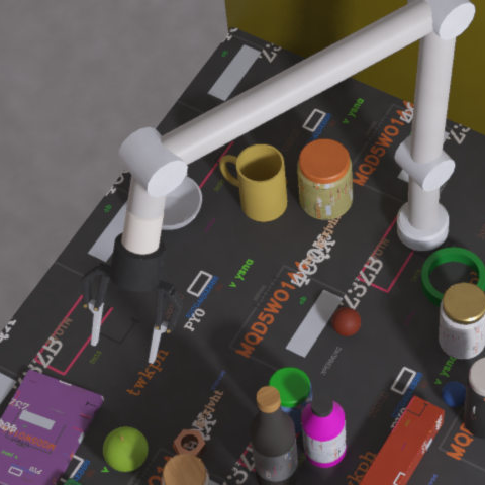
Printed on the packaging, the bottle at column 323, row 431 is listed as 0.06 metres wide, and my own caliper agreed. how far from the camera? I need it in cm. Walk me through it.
Real size ≈ 6.0 cm (from the question)
Endpoints: (303, 432), (344, 429)
Size in the image = √((344 - 303)² + (432 - 429)²) = 41 px
Focal length ≈ 1750 px
Distance = focal length × real size / size in the image = 1750 × 6.0 / 41 = 256.1 cm
